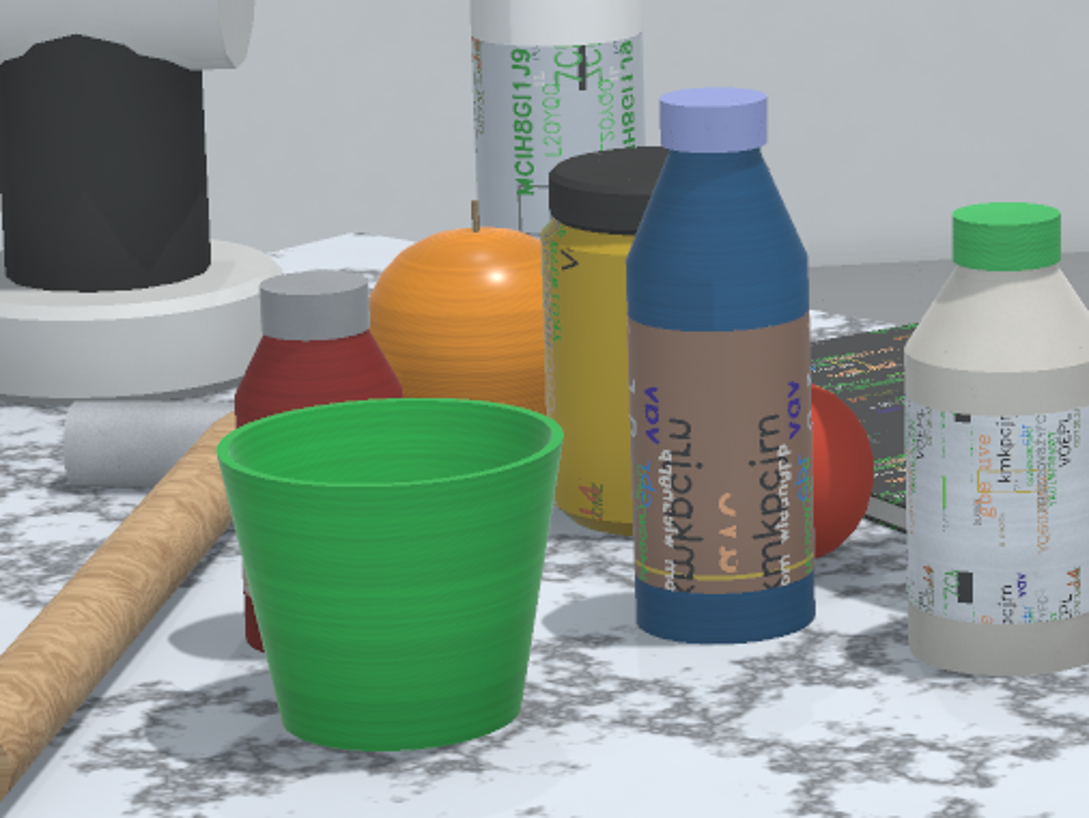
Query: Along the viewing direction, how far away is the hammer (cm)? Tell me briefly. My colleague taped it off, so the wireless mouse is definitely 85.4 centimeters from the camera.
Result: About 121.8 centimeters from the camera.
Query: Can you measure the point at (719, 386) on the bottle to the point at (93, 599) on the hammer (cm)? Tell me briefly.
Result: Estimated: 18 centimeters.
